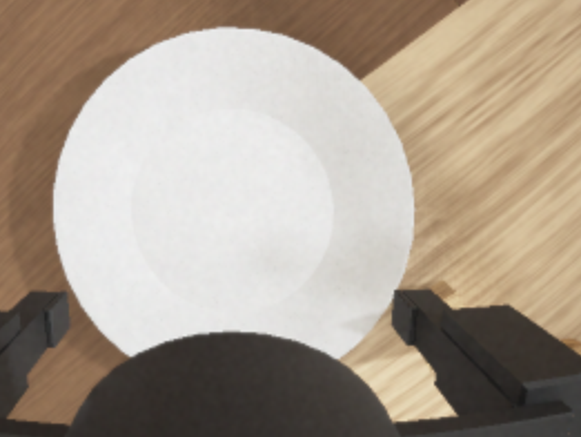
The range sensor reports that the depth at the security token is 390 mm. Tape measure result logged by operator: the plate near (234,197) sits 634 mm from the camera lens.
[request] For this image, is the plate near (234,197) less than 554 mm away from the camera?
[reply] no
